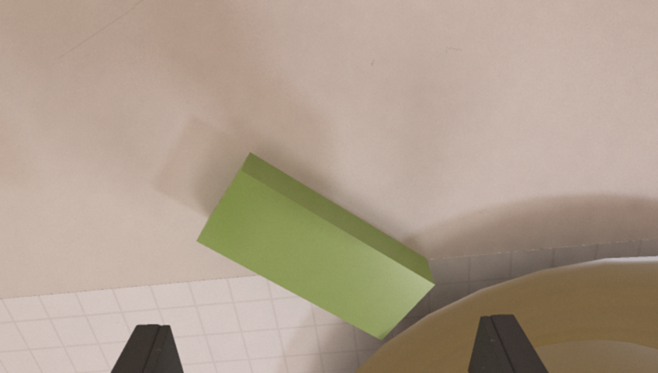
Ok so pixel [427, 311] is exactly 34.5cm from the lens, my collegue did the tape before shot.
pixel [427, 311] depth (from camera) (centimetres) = 34.5
